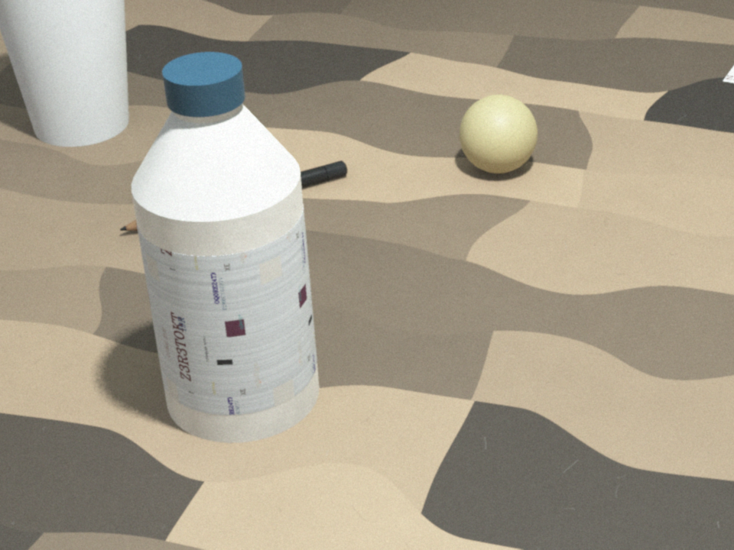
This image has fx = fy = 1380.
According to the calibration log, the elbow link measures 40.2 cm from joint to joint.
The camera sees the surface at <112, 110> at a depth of 81.4 cm.
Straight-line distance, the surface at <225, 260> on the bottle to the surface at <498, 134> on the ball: 24.8 cm.
